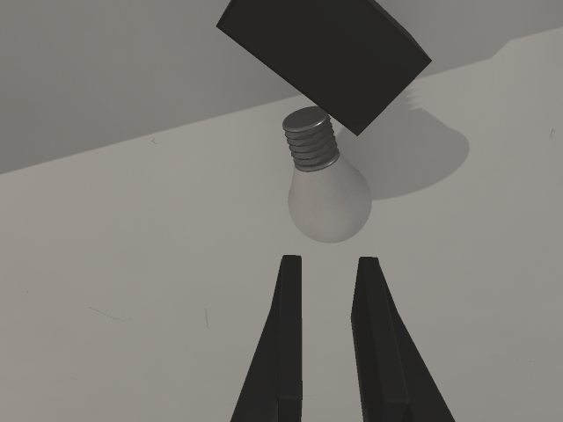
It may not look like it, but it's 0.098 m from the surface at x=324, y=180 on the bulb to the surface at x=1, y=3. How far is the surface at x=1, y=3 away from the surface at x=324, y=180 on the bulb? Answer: 0.098 m
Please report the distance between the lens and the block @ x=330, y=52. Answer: 0.096 m
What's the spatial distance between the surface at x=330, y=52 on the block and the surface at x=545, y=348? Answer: 0.177 m
